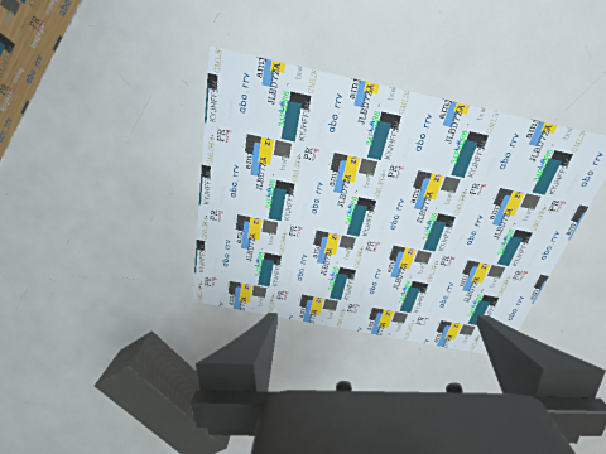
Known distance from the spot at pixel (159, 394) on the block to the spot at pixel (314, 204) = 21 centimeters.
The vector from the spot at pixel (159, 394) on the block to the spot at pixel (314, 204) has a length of 21 centimeters.
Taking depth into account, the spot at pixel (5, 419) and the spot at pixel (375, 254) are 44 centimeters apart.
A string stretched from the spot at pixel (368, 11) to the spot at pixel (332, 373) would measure 31 centimeters.
